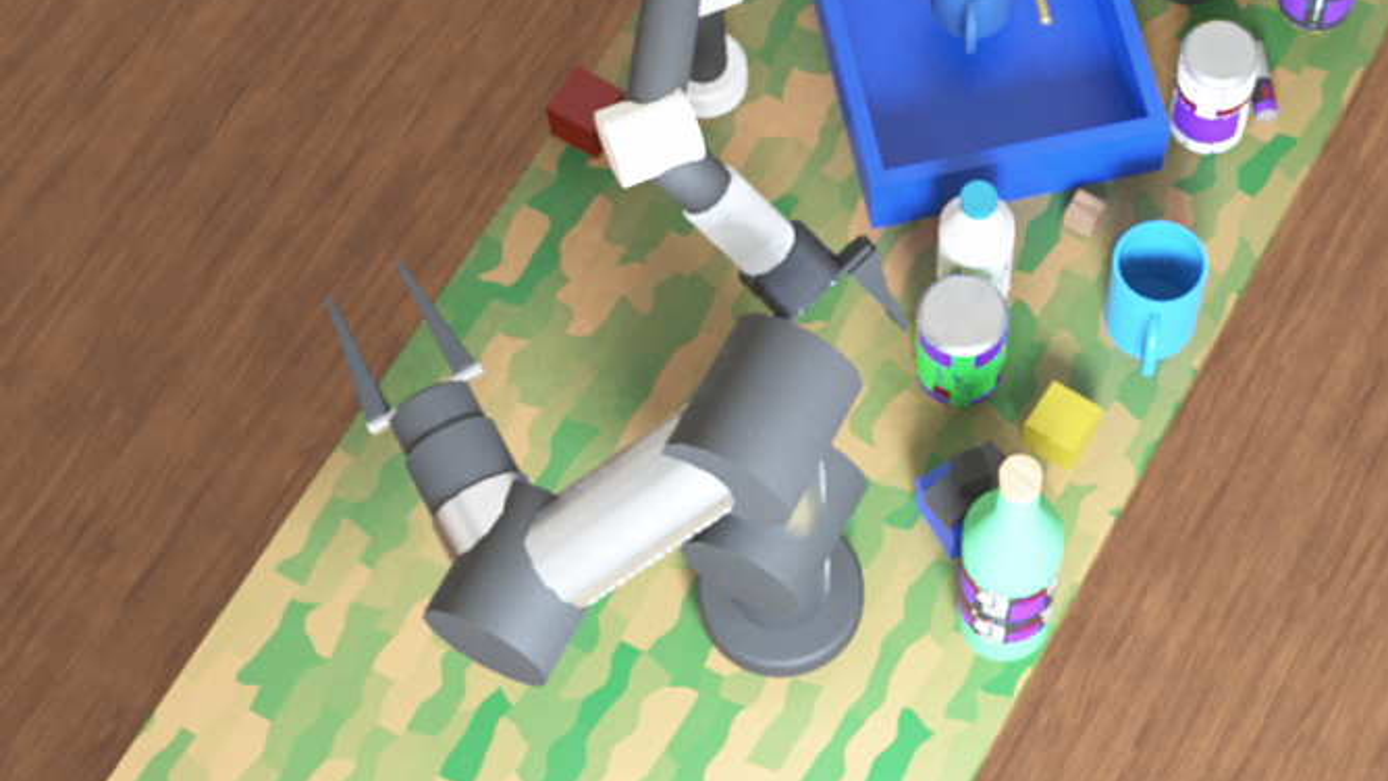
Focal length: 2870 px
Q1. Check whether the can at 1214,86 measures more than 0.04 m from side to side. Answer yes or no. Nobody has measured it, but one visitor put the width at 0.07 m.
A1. yes

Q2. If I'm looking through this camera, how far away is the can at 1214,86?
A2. 2.41 m

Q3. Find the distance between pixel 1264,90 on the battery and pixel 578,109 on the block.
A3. 0.6 m

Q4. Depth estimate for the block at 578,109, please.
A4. 2.48 m

